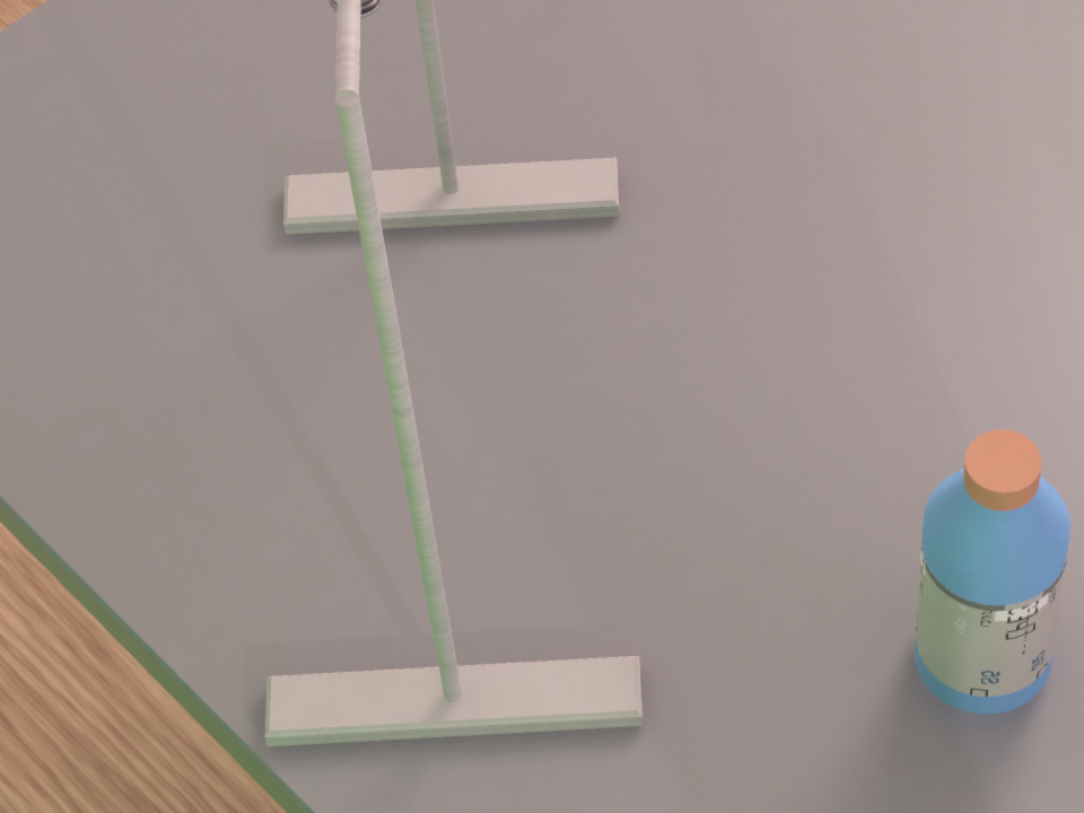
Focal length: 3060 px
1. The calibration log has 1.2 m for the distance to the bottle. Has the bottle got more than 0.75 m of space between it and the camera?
yep
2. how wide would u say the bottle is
0.06 m wide.
